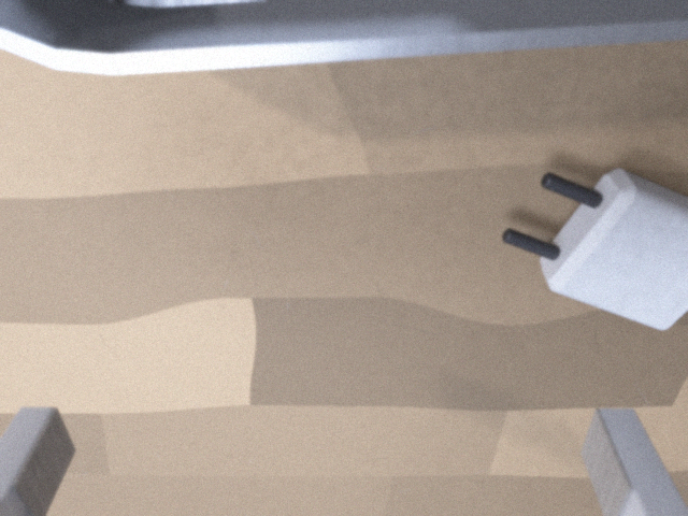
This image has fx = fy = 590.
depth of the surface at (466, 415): 8.8 inches.
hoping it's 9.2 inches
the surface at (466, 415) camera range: 8.8 inches.
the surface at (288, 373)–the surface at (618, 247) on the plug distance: 4.6 inches.
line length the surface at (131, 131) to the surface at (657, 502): 5.6 inches.
